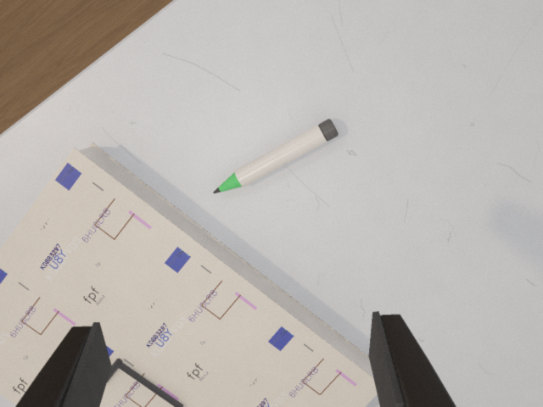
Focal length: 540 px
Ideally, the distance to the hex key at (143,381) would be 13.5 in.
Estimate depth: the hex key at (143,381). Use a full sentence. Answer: Measured from the camera, the hex key at (143,381) is 13.8 in away.
